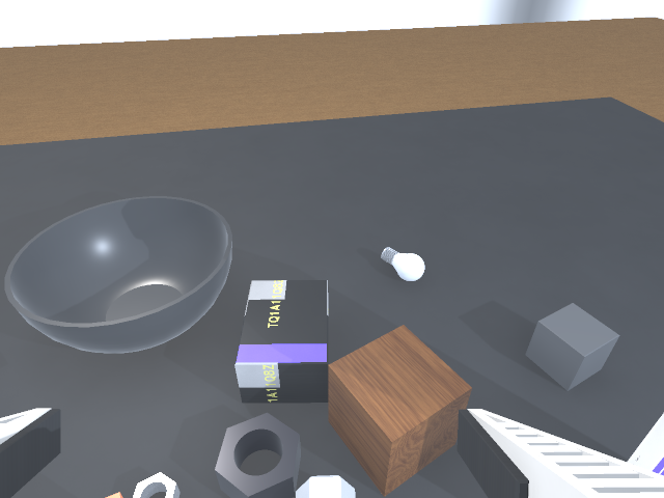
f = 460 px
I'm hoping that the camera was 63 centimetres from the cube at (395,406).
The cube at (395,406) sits 21.6 centimetres from the camera.
